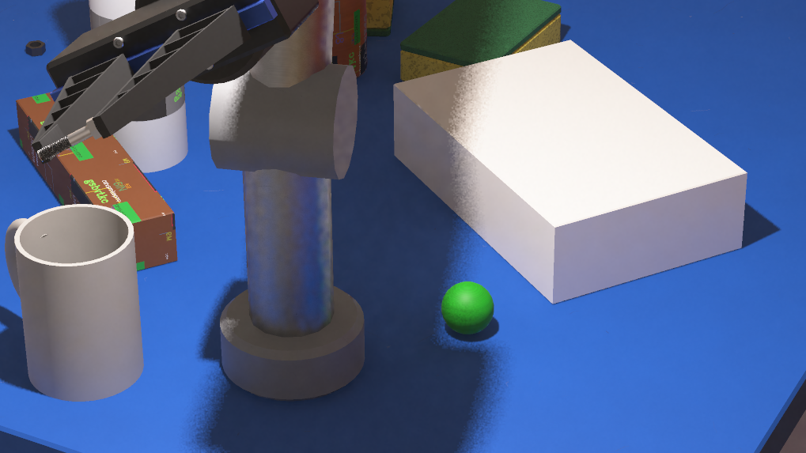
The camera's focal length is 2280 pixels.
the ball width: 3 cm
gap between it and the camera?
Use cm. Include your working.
Physical size = 3.0 cm (as stated)
Endpoints: (441, 307), (493, 307)
Size in pixels = 493 - 441 = 52 px
Distance = focal length * physical size / size in pixels = 2280 * 3.0 / 52 = 131.5 cm
